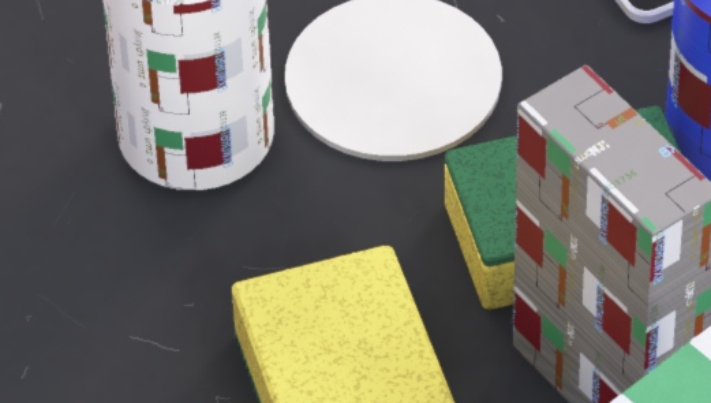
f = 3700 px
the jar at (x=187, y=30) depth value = 1.62 meters.
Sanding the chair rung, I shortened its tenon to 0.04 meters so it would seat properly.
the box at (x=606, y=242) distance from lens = 1.52 meters.
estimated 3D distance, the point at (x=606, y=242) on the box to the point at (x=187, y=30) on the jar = 0.22 meters.
